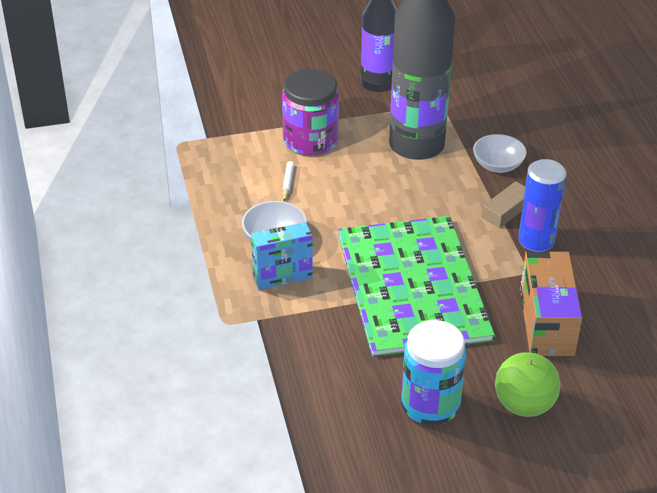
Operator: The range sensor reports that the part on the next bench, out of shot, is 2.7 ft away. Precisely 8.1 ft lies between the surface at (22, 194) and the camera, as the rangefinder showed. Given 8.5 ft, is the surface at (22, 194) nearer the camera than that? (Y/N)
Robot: Y
